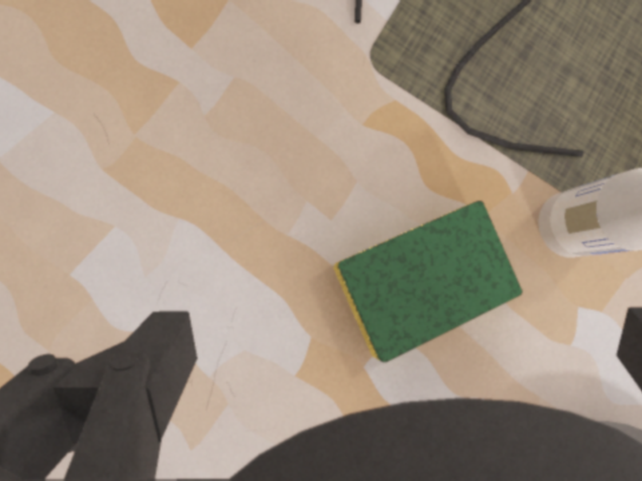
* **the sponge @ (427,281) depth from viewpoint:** 12.2 inches
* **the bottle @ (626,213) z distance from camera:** 10.6 inches
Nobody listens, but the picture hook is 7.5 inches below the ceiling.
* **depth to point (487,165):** 13.7 inches
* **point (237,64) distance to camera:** 13.1 inches
